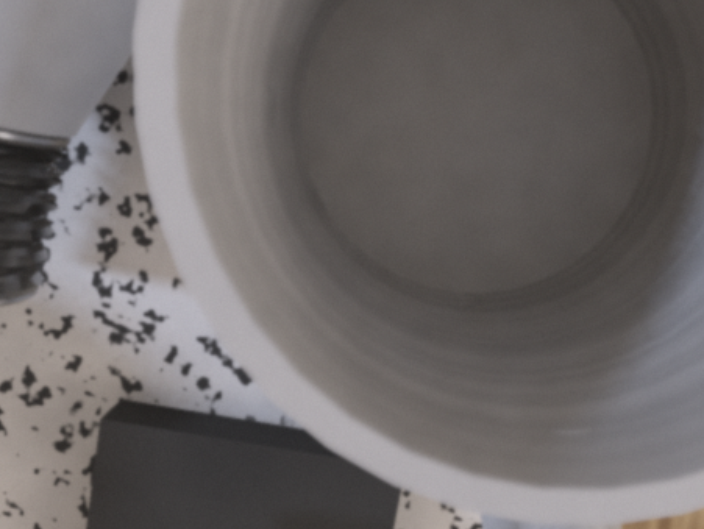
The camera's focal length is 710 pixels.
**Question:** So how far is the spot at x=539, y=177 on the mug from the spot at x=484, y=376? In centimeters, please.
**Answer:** about 5.4 centimeters

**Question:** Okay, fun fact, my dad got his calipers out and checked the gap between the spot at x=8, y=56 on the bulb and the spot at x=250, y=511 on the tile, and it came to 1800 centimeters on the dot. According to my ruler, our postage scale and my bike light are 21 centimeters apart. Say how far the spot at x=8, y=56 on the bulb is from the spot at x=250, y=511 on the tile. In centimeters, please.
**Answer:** Roughly 8.4 centimeters. The 1800 centimeters figure must have the wrong number or unit.

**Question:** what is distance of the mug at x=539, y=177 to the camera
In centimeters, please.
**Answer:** about 12.3 centimeters

